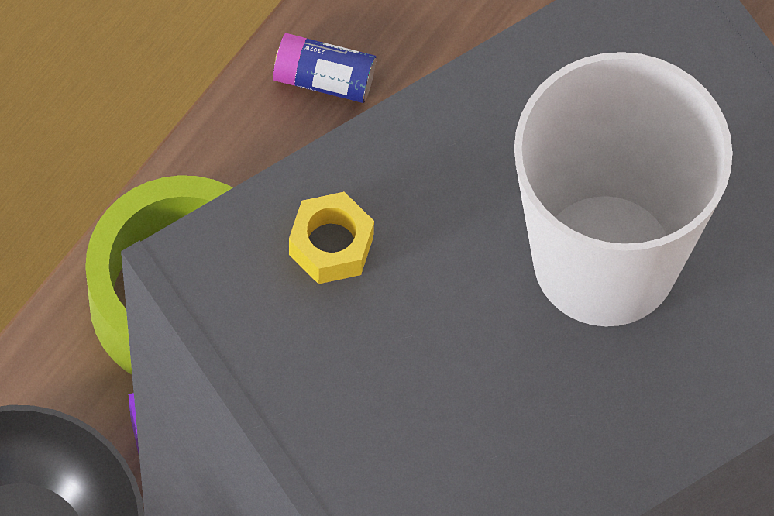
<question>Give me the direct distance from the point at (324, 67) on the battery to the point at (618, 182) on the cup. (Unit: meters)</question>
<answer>0.48</answer>
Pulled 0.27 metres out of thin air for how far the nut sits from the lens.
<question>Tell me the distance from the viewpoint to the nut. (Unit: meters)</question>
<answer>1.9</answer>
